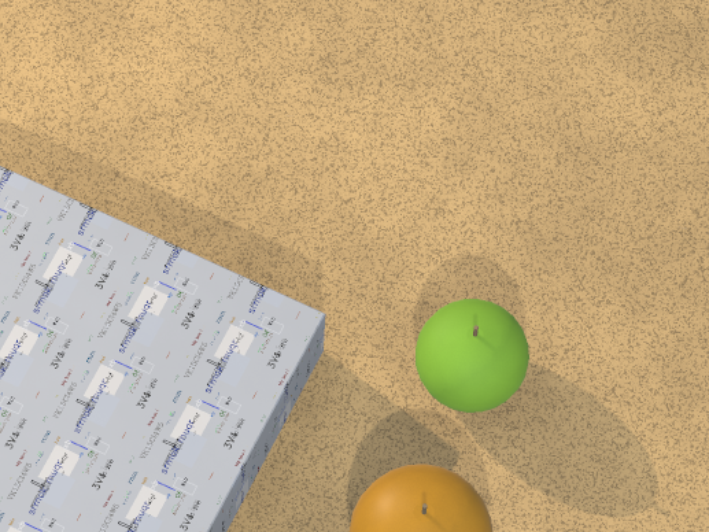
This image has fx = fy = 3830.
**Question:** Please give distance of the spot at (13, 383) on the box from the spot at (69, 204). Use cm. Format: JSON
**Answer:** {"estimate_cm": 11}

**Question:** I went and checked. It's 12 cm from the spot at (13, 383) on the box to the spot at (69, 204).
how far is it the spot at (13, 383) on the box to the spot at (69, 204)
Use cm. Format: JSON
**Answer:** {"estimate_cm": 12}

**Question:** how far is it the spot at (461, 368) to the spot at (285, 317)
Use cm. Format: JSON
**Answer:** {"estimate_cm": 11}

